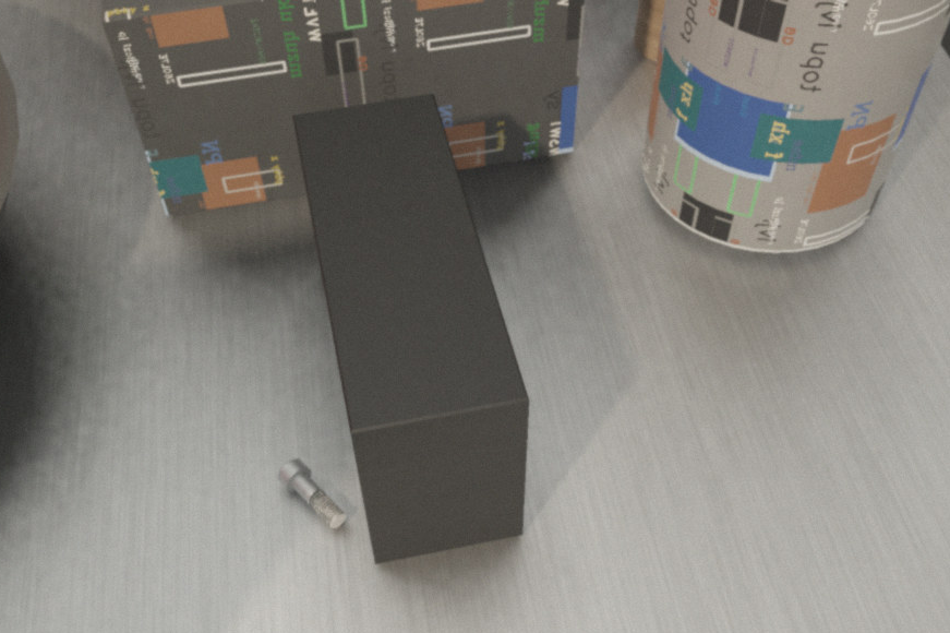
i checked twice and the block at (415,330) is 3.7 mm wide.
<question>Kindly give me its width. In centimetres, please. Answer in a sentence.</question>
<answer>3.7 mm can't be right. It looks like about 3.7cm.</answer>
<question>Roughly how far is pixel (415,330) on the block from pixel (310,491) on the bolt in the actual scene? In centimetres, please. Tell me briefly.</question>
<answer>~6cm</answer>
